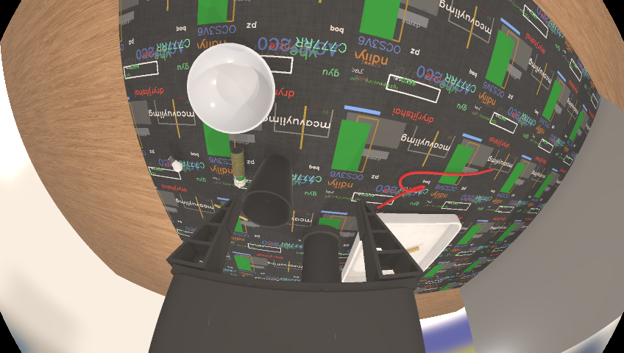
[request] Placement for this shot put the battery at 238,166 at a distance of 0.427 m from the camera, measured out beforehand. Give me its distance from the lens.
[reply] 0.427 m
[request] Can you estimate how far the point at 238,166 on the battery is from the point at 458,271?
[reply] 1.135 m
